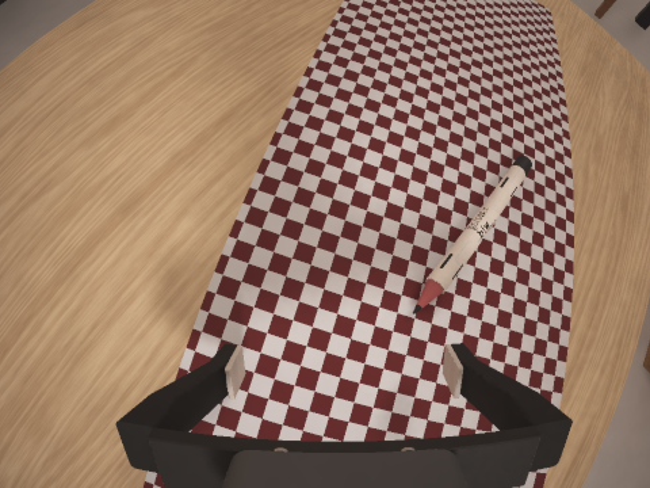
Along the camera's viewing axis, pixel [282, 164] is 22 cm out.
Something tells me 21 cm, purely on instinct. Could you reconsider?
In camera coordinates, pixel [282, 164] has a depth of 22 cm.
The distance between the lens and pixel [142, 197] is 20 cm.
